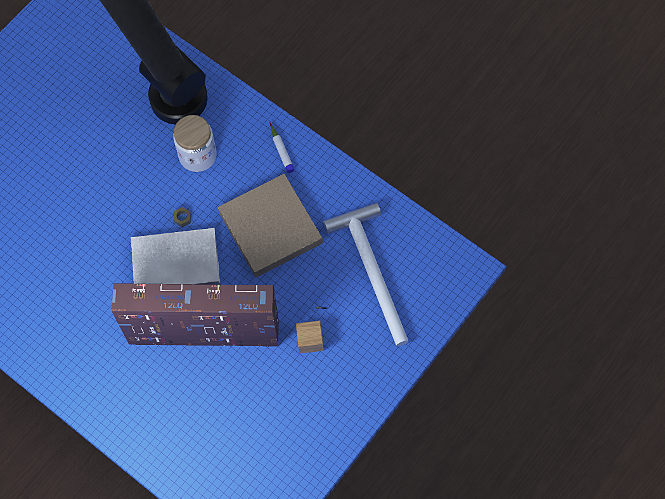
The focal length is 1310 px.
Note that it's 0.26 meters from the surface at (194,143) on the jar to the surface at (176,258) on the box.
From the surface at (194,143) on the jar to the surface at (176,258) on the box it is 0.26 meters.
